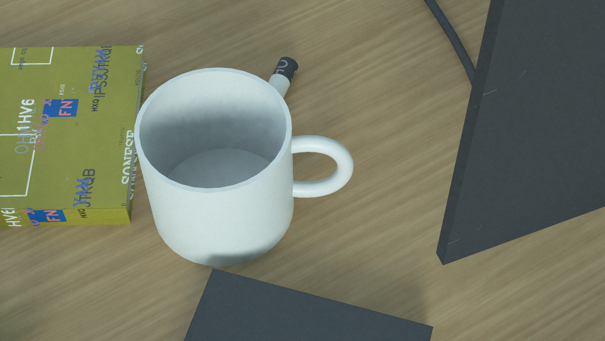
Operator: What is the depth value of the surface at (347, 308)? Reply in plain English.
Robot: 0.541 m.
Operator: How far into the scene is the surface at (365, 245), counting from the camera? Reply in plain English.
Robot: Estimated at 0.59 m.
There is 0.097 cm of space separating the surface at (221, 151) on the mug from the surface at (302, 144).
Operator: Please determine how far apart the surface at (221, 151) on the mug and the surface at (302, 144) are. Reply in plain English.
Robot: That 0.097 cm doesn't fit this picture. I'd estimate 0.097 m.
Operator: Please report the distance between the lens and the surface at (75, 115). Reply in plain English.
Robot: It's about 0.626 m away.
